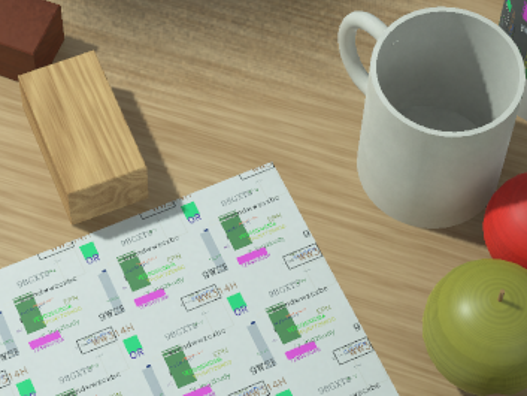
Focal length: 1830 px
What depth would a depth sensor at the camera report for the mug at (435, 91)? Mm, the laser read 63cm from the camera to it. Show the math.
Depth ≈ 63.0 cm, as given
There's nothing to calculate: the depth is 63.0 cm.
